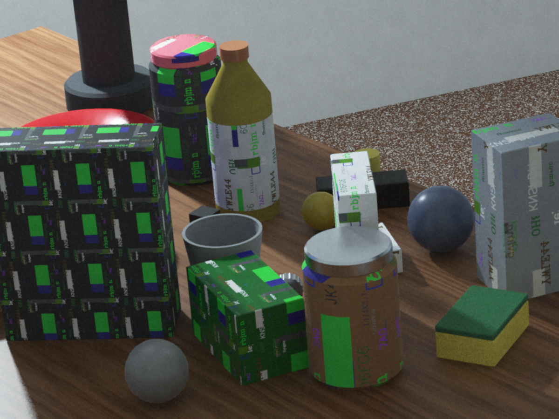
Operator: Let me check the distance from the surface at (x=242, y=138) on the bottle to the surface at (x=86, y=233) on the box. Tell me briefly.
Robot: Close to 0.9 ft.
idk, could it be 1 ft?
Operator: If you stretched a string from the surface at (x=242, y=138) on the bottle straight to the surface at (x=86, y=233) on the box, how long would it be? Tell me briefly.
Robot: Approximately 0.9 ft.
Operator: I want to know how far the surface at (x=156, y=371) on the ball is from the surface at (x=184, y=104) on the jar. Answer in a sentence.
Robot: It comes to 1.6 ft.
